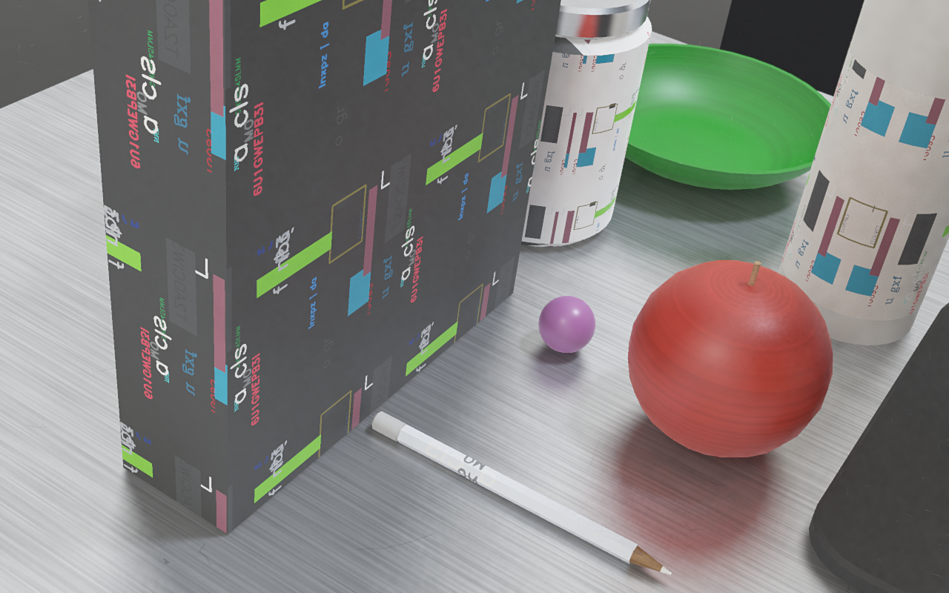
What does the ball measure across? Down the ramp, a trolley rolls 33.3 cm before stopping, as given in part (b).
2.5 cm

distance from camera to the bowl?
75.2 cm

